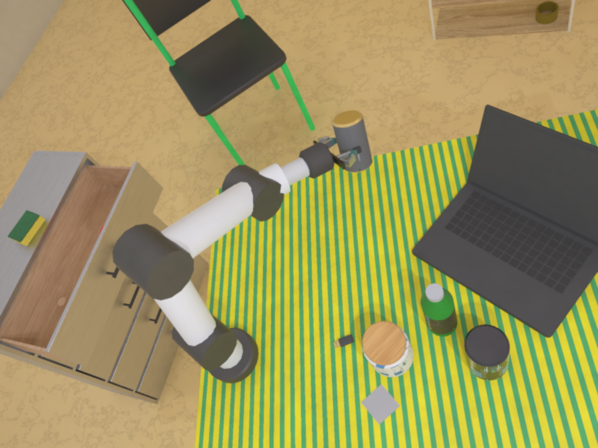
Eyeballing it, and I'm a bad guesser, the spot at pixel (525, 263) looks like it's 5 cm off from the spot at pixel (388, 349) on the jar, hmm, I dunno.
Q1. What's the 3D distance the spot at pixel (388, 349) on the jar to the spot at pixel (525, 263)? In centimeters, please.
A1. 34

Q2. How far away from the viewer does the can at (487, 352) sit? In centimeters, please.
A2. 87

